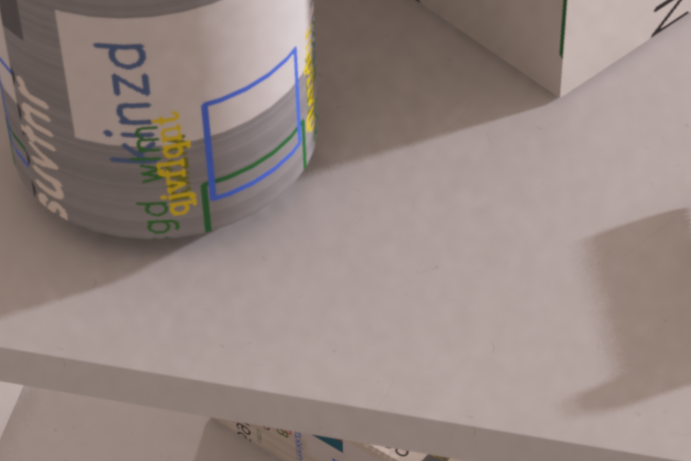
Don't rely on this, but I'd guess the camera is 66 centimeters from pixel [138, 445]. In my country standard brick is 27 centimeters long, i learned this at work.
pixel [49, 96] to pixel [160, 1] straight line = 3 centimeters.
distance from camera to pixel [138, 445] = 53 centimeters.
